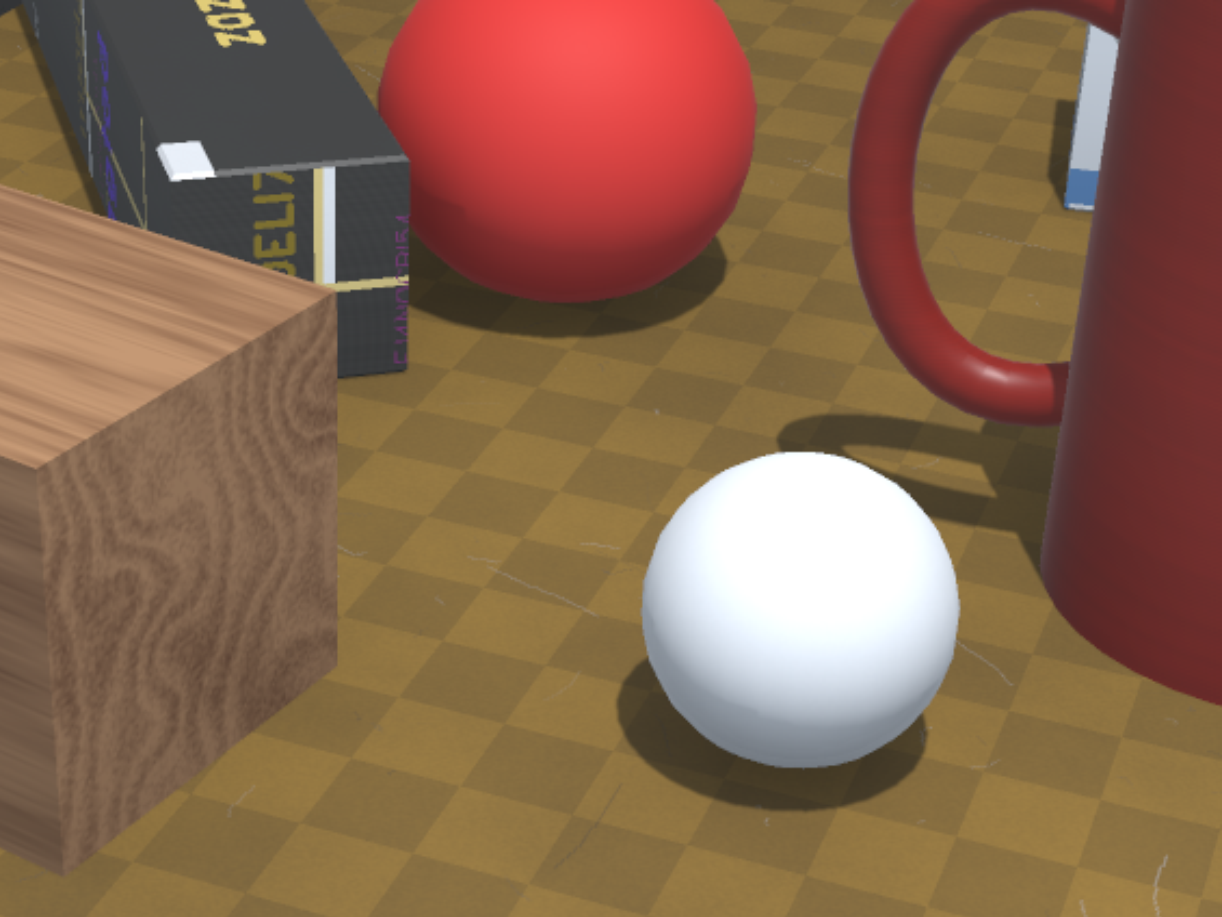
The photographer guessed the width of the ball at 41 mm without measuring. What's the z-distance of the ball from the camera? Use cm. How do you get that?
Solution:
True size ≈ 4.2 cm
Endpoints: (643, 609), (959, 609)
Size in the image = 959 - 643 = 316 px
Focal length ≈ 2670 px
Depth = focal length × true size / size in the image = 2670 × 4.2 / 316 = 35.5 cm
